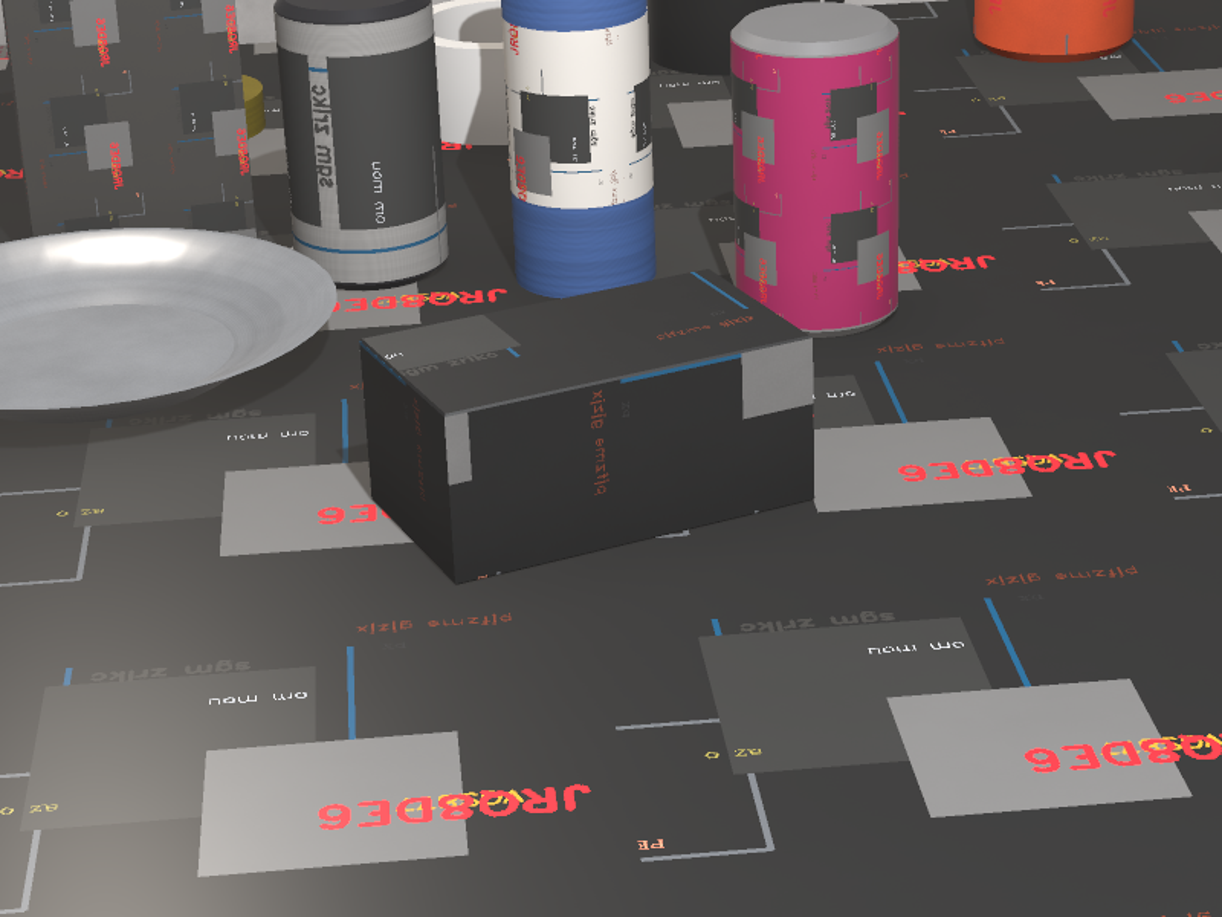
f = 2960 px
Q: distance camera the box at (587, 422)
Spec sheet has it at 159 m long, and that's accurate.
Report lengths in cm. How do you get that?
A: 159 m can't be right, so I'll go by the picture.
Actual span ≈ 15.9 cm
Opposite edges: (370, 469), (812, 380)
Span in the image = √((812 - 370)² + (469 - 380)²) = 451 px
Depth = focal length · actual span / span in the image = 2960 · 15.9 / 451 = 104.4 cm
